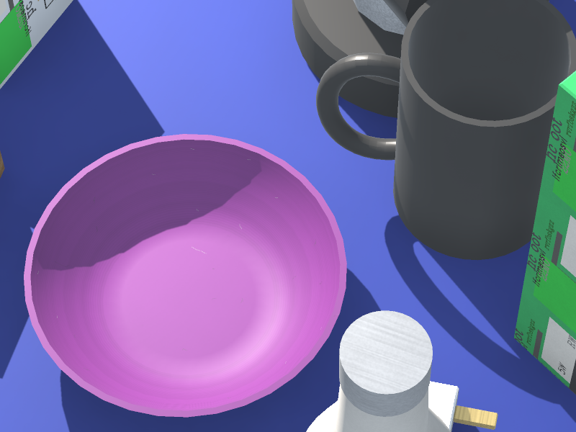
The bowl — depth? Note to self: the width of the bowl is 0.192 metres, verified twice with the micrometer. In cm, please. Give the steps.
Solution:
Physical size = 19.2 cm (from the question)
Edge pixels: (24, 275), (345, 275)
Apparent size = 345 − 24 = 321 px
Focal length ≈ 2050 px
Depth = focal length × physical size / apparent size = 2050 × 19.2 / 321 = 122.6 cm
